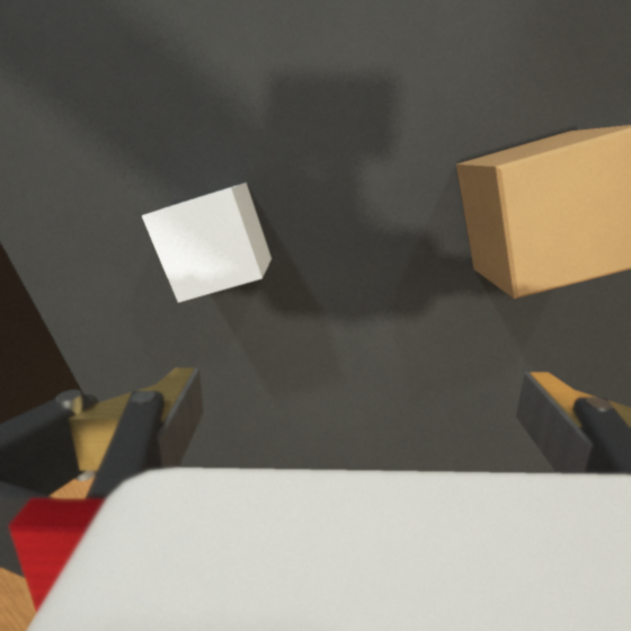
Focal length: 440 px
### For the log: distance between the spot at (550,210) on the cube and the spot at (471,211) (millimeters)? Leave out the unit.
40

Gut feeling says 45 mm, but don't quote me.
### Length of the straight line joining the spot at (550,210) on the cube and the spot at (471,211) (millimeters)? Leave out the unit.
40

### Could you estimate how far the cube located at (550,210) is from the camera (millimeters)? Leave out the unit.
153

